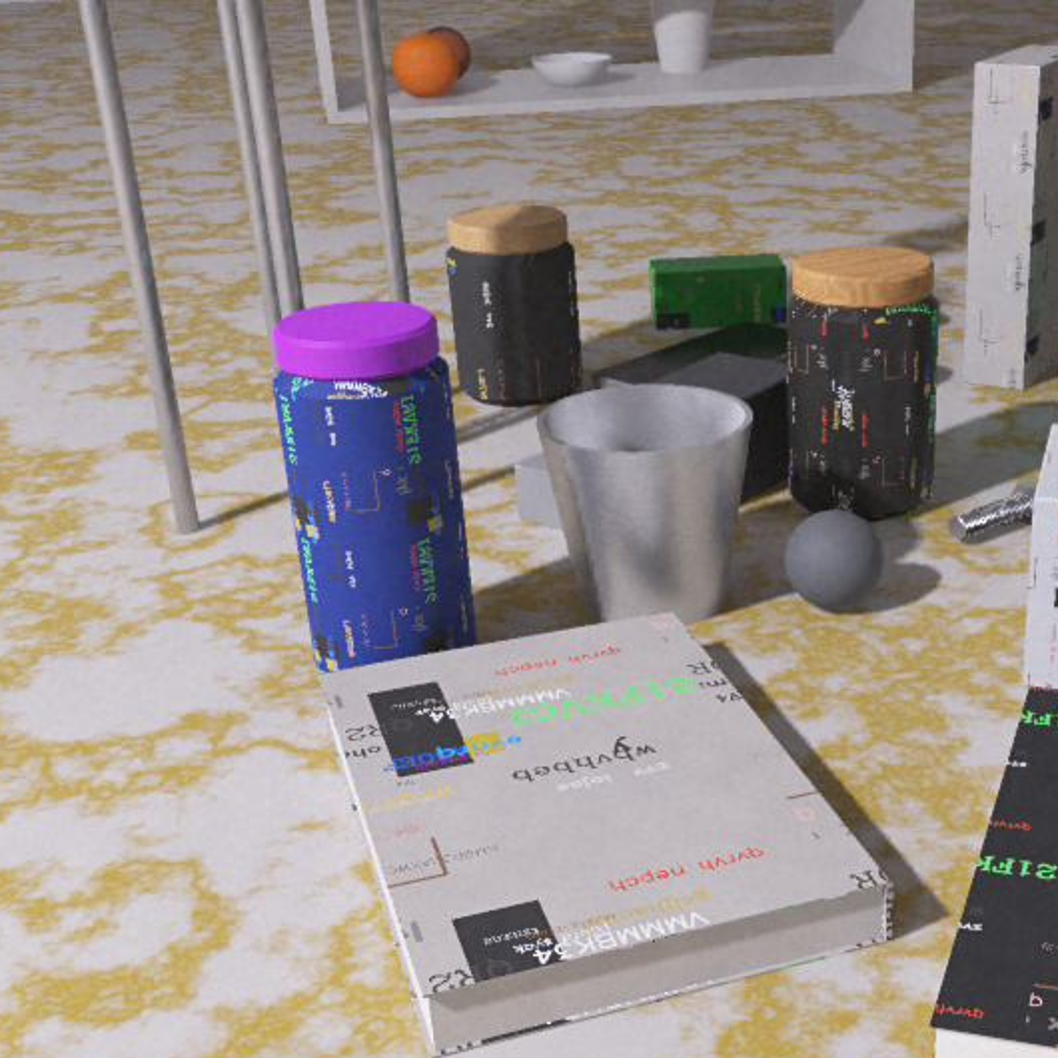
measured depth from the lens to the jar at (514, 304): 944 millimetres.
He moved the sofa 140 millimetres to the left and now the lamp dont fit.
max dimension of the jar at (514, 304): 113 millimetres.
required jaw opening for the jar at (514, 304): 71 millimetres.
